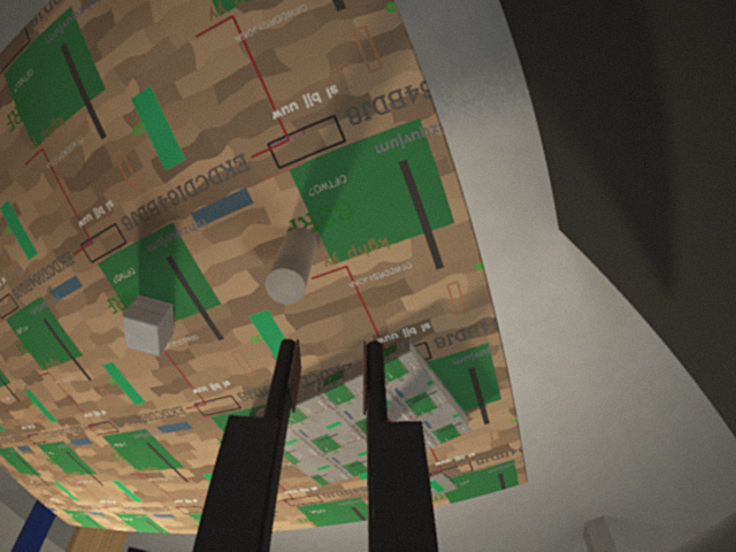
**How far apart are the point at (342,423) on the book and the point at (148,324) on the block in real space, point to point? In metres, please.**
0.22

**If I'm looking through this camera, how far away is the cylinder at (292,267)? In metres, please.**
0.264

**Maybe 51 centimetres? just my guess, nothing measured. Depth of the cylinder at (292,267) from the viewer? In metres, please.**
0.264

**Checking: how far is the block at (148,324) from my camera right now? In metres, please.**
0.325

